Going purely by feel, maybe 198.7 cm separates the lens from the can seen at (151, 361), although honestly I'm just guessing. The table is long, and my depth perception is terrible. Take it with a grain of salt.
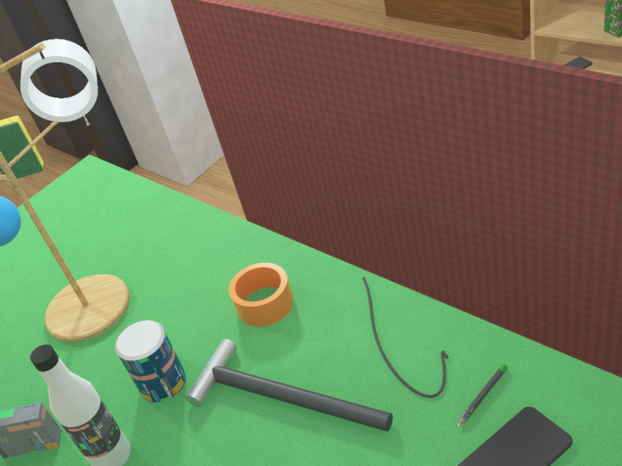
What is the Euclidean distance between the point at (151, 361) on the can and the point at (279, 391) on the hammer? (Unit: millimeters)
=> 187 millimeters
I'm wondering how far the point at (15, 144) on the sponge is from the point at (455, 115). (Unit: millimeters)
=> 763 millimeters
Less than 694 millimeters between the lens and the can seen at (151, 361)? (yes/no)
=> no
